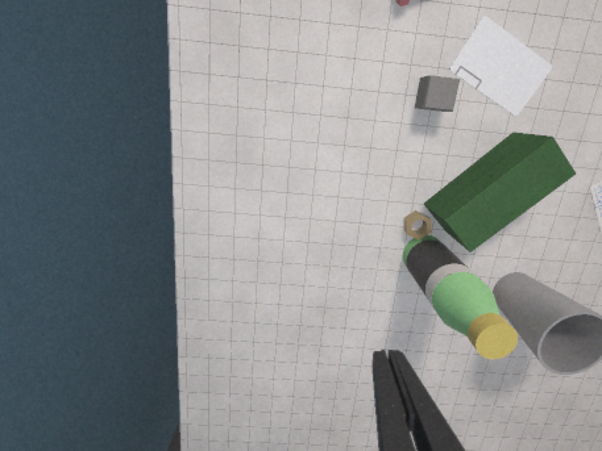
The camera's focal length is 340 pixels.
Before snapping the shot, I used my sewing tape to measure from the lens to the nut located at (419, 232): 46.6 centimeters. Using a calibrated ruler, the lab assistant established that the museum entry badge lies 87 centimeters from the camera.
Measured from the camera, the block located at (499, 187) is 37.8 centimeters away.
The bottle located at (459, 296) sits 34.1 centimeters from the camera.
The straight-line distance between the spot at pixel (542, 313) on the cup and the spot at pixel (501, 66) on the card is 30.4 centimeters.
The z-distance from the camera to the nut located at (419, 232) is 46.6 centimeters.
